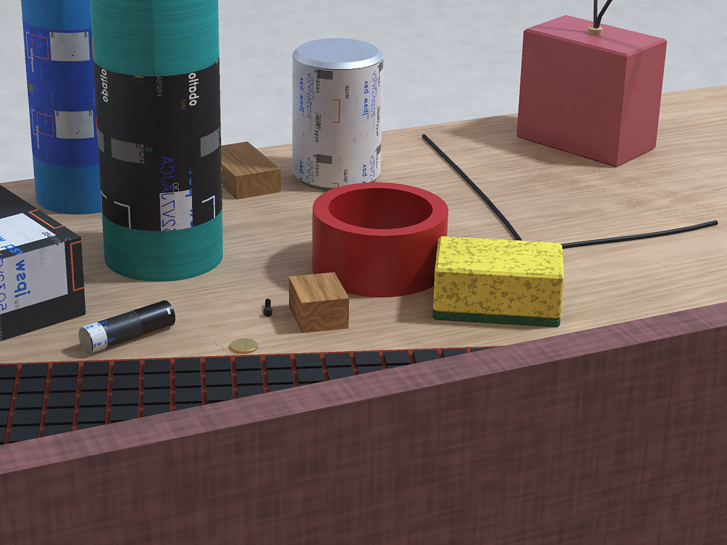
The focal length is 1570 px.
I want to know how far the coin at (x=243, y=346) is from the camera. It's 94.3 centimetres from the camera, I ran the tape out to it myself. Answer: 94.3 centimetres
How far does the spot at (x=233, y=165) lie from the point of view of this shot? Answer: 116.3 centimetres
